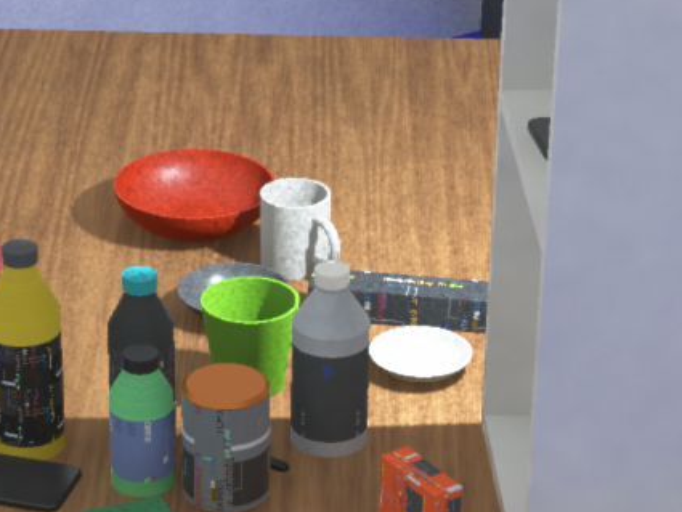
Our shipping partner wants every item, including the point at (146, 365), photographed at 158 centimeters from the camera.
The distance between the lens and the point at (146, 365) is 213 centimeters.
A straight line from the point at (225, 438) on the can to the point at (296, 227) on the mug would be 44 centimeters long.
